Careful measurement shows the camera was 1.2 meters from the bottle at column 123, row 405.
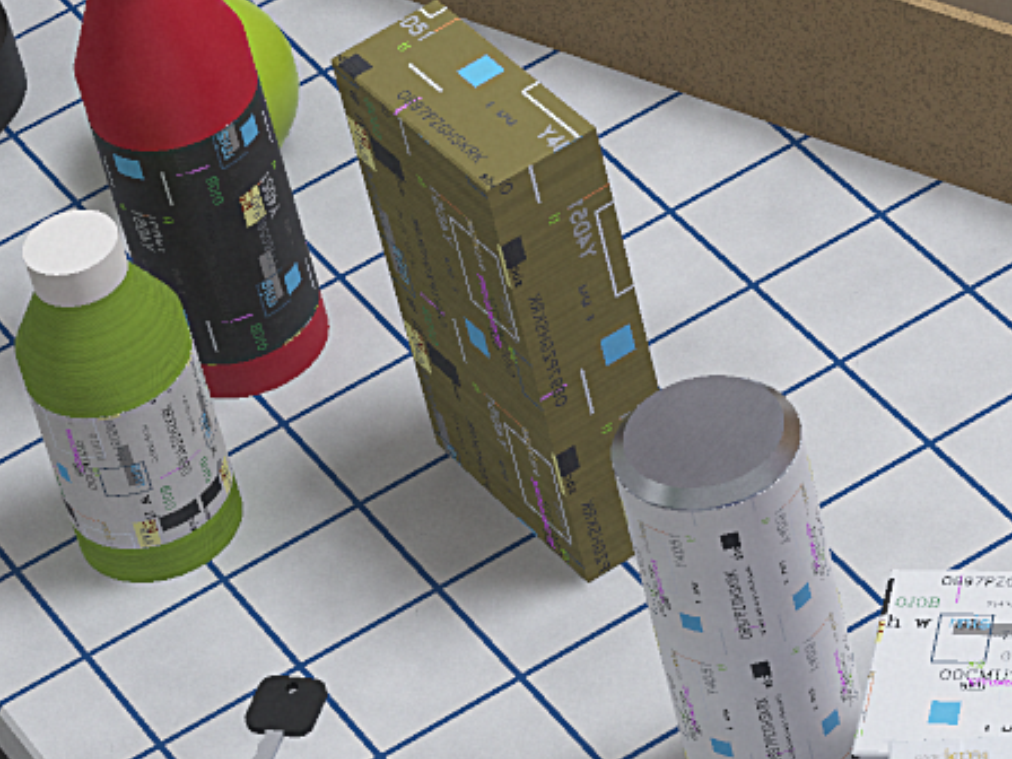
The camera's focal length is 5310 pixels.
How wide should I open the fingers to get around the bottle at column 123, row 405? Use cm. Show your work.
Depth ~ 120.0 cm, as given
Opposite edges: (39, 421), (200, 368)
Size in pixels = sqrt((200 - 39)**2 + (421 - 368)**2) = 169 px
Physical size = depth * size in pixels / focal length = 120.0 * 169 / 5310 = 3.8 cm
